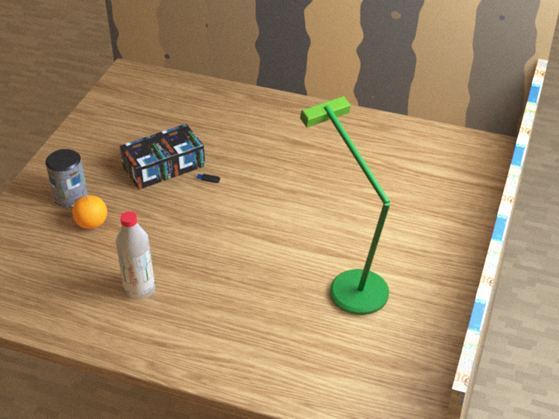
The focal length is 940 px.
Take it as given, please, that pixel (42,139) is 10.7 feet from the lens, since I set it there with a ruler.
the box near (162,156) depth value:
6.8 feet
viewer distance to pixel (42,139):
10.7 feet
